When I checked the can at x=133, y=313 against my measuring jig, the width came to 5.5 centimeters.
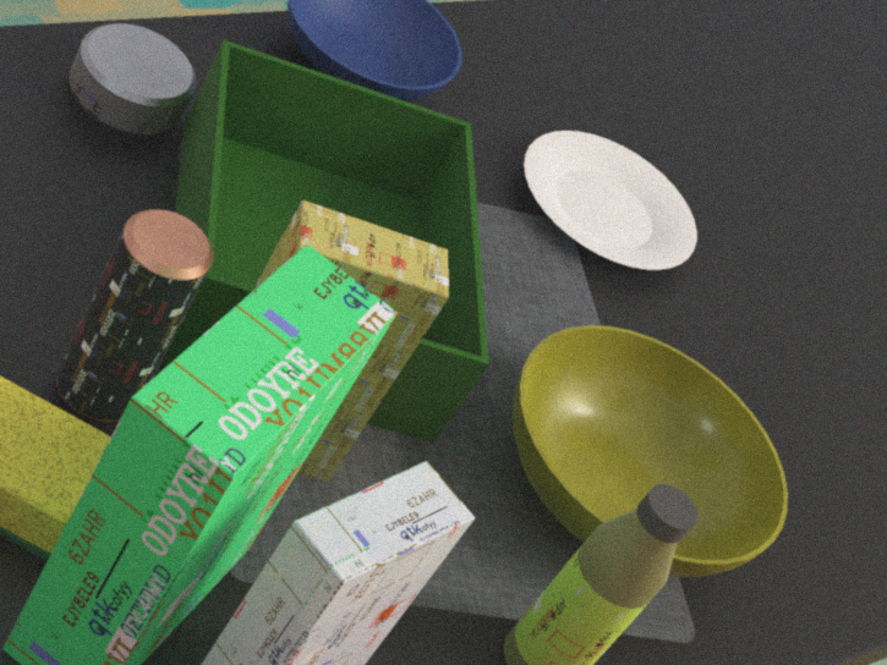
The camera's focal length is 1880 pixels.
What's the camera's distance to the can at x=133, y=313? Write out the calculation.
Physical size ≈ 5.5 cm (from the question)
Endpoints: (92, 295), (174, 336)
Size in pixels = sqrt((174 - 92)^2 + (336 - 295)^2) = 92 px
Distance from the camera = focal length * physical size / size in pixels = 1880 * 5.5 / 92 = 112.4 cm
